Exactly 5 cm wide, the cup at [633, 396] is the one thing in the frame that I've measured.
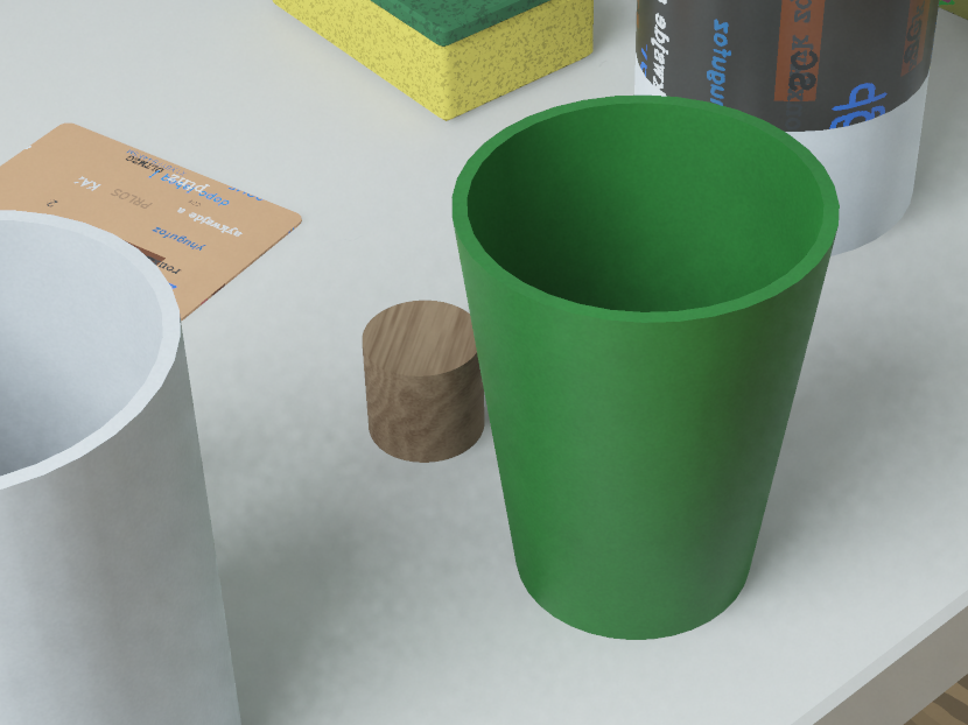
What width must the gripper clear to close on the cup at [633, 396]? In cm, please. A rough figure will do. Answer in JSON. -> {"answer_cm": 5}
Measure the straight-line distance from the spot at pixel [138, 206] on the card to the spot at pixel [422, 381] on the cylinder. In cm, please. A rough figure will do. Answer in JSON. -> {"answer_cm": 10}
